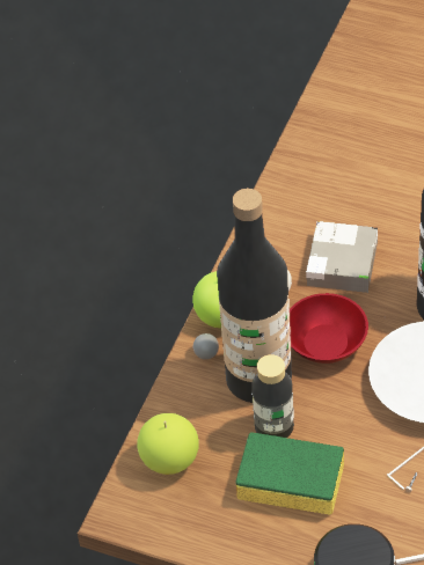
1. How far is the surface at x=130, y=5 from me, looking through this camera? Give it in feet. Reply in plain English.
The camera is separated from the surface at x=130, y=5 by 13 ft.
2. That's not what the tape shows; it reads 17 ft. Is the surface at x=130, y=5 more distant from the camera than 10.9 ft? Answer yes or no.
Yes.
